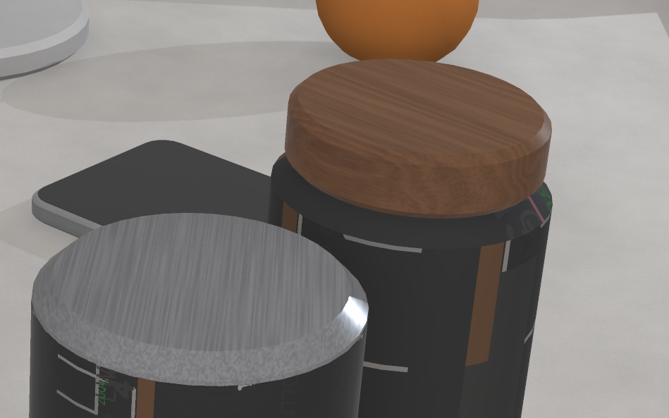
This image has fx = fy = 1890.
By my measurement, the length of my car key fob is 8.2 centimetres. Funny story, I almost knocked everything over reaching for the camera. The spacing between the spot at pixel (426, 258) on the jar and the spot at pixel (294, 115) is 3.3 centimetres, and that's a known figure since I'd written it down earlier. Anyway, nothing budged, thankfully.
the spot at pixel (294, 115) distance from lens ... 31.2 centimetres
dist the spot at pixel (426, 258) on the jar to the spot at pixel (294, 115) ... 3.3 centimetres
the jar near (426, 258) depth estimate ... 30.3 centimetres
